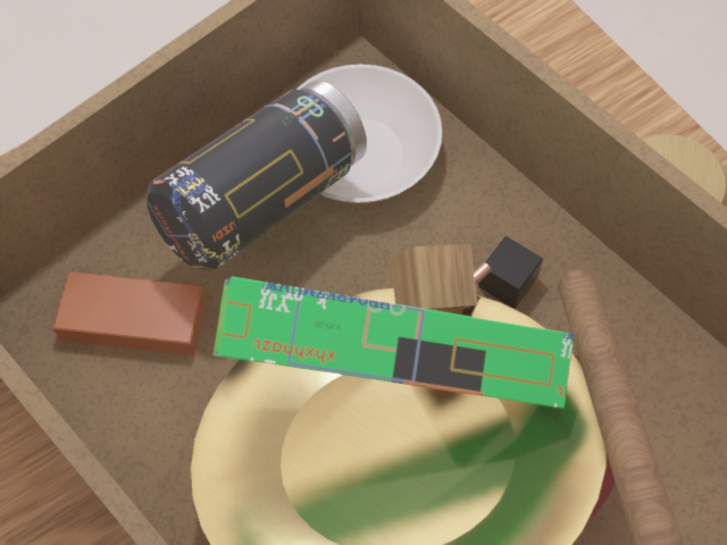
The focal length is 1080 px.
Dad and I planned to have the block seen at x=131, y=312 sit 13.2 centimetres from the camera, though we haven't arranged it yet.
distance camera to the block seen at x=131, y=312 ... 75.7 centimetres
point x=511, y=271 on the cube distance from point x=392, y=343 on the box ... 17.4 centimetres
